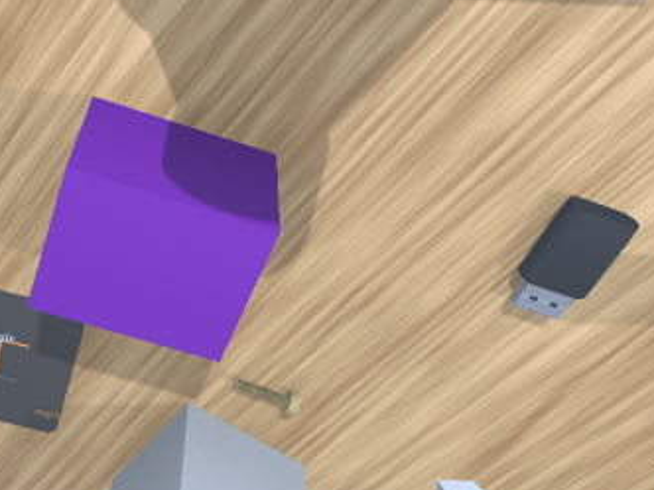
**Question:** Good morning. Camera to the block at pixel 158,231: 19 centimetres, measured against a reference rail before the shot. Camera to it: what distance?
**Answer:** 19 centimetres

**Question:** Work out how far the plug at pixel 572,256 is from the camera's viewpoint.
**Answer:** Around 23.9 centimetres

